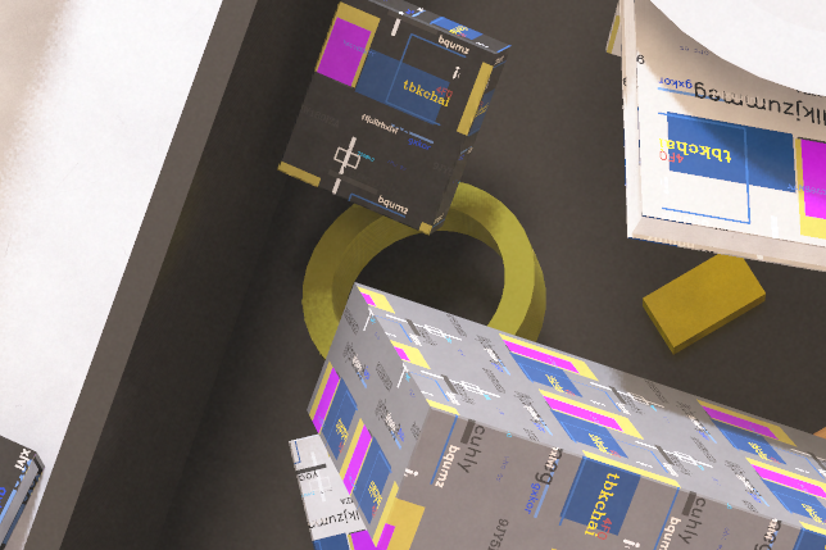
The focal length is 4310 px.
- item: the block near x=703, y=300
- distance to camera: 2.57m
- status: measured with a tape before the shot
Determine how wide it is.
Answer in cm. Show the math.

Distance from the camera ≈ 257.0 cm (given)
Edges: (688, 272), (719, 325)
Span in pixels = √((719 − 688)² + (325 − 272)²) = 61 px
Real span = distance from the camera × span in pixels / focal length = 257.0 × 61 / 4310 = 3.6 cm
